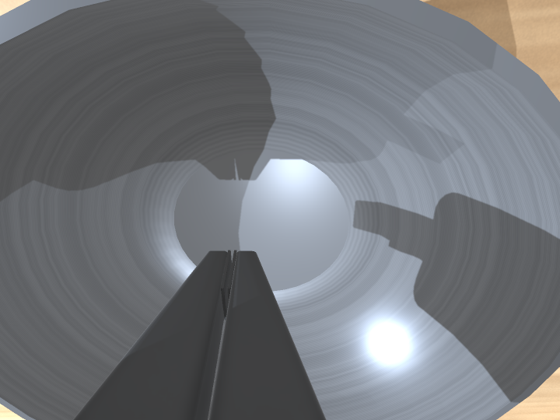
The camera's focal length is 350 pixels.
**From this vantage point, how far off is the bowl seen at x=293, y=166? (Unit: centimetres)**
12.6 cm

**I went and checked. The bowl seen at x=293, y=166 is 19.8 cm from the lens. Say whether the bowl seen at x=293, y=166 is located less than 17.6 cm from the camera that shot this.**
no

